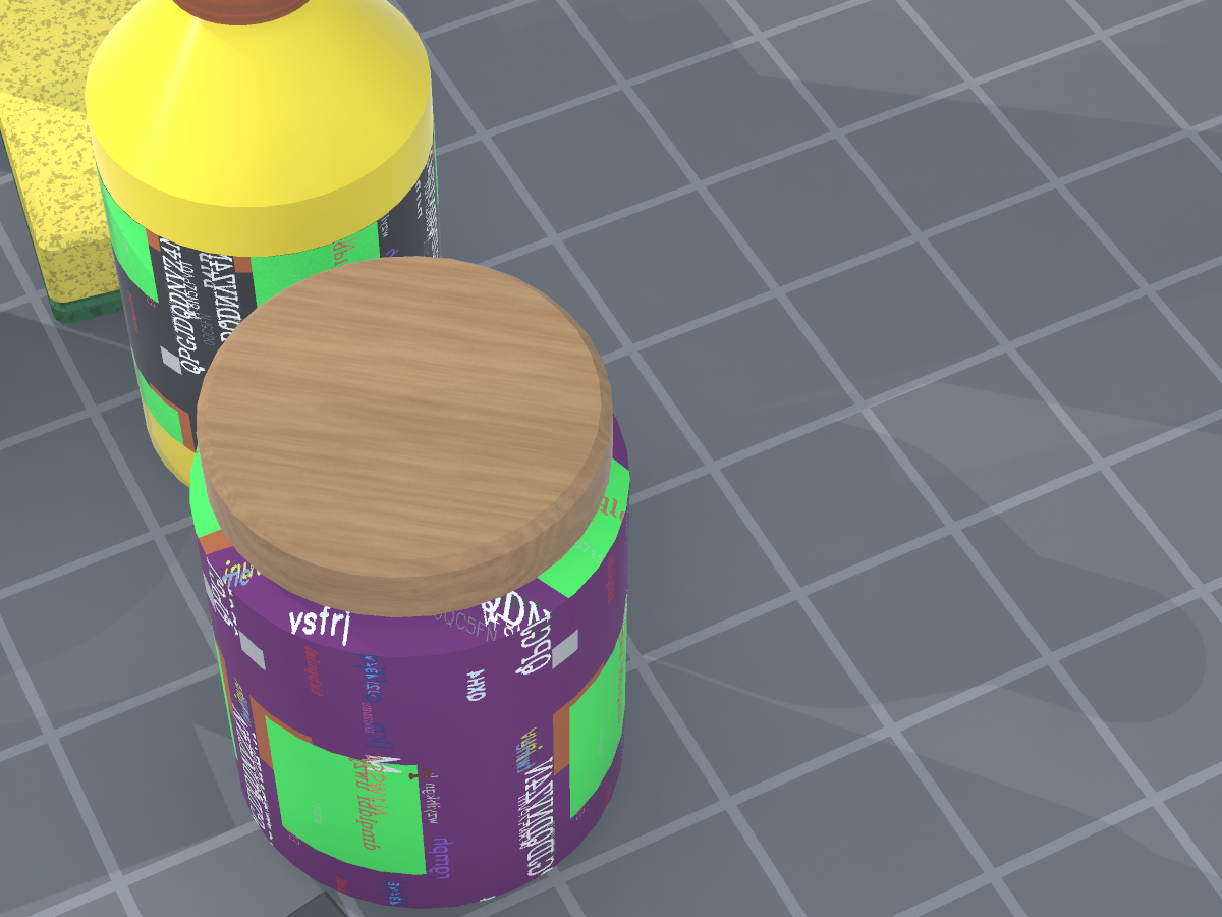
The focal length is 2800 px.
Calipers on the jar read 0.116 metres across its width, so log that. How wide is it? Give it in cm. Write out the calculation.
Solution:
True size = 11.6 cm (your figure)
There's nothing to calculate: the width is 11.6 cm.
